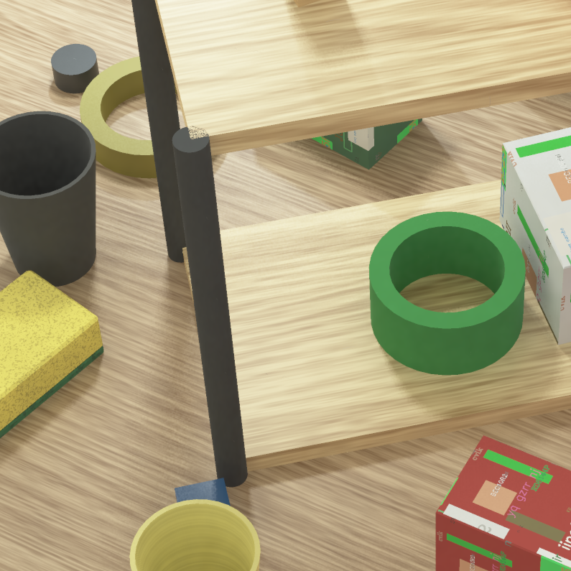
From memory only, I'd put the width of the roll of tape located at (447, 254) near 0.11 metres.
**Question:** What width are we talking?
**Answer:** 0.1 metres

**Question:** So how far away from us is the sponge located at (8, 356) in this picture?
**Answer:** 1.37 metres

